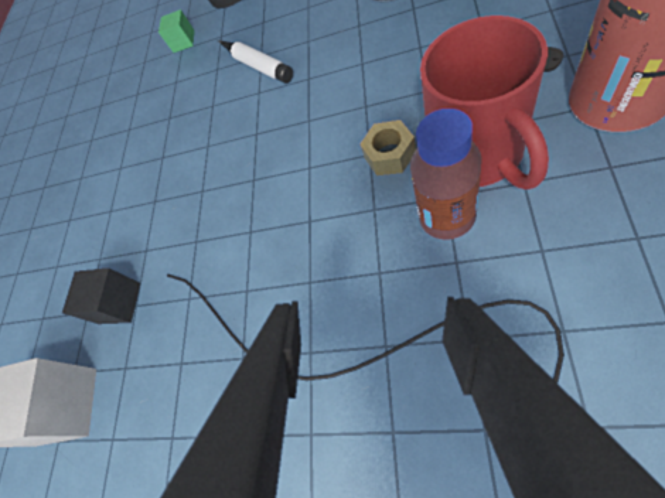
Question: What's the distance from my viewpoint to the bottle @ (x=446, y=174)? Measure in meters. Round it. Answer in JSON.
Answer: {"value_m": 0.23}

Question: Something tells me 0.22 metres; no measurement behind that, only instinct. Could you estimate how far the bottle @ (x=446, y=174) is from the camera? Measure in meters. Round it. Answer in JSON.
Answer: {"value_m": 0.23}

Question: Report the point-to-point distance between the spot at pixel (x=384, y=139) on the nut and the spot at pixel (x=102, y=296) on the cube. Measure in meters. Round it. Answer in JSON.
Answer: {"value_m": 0.27}

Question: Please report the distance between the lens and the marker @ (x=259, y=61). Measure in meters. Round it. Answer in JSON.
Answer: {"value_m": 0.42}

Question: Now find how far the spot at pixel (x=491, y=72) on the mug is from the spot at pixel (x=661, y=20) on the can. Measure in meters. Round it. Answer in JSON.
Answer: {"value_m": 0.1}

